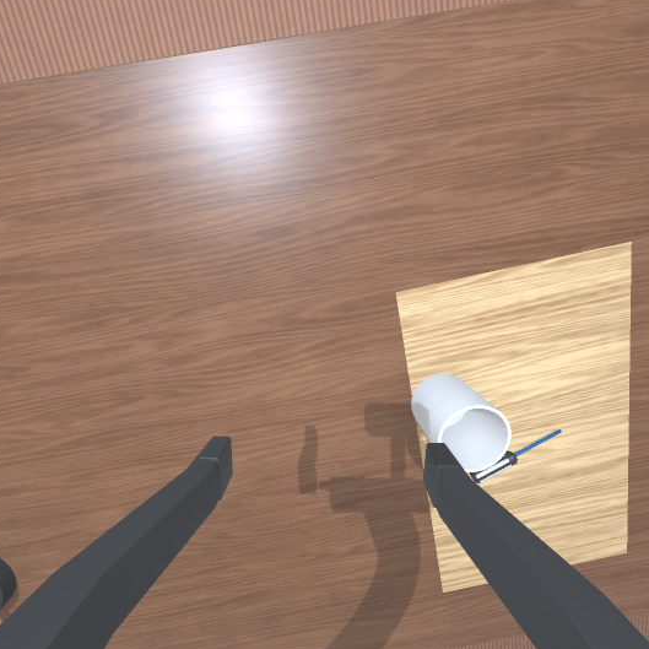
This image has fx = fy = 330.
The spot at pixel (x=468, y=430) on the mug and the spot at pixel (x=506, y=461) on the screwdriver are 74 mm apart.
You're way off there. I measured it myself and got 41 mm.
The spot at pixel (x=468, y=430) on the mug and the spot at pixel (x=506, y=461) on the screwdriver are 41 mm apart.
